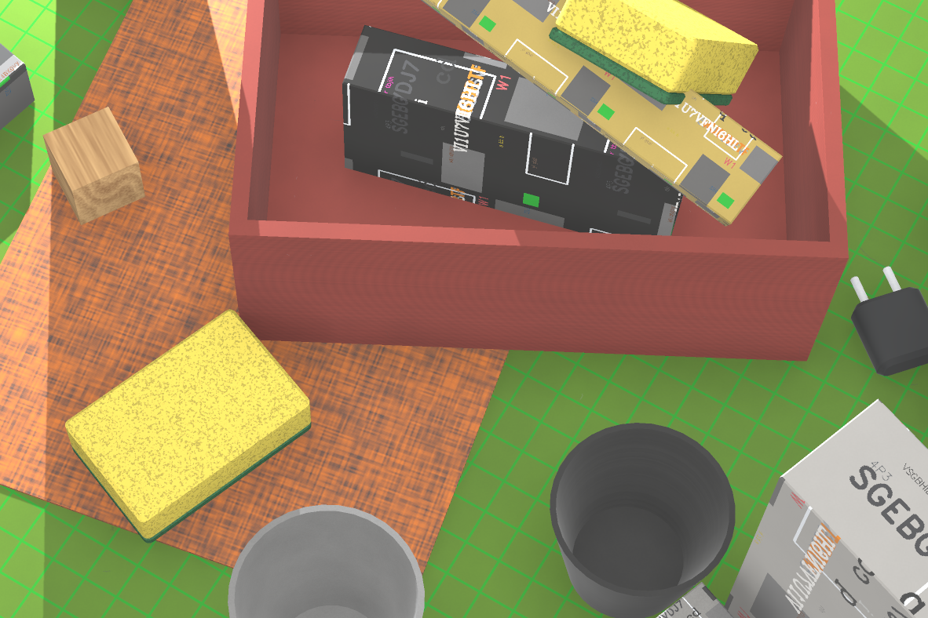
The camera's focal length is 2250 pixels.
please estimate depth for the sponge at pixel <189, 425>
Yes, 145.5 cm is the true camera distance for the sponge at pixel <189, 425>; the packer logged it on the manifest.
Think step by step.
Distance = 145.5 cm (your figure)
Answer: 145.5 cm
